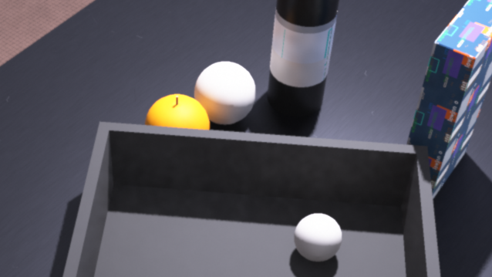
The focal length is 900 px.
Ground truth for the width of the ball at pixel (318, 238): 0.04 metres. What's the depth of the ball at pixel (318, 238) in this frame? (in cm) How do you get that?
Real size = 4.0 cm (your figure)
Opposite edges: (294, 237), (341, 237)
Size in the image = 341 - 294 = 47 px
Distance from the camera = focal length * real size / size in the image = 900 * 4.0 / 47 = 76.6 cm
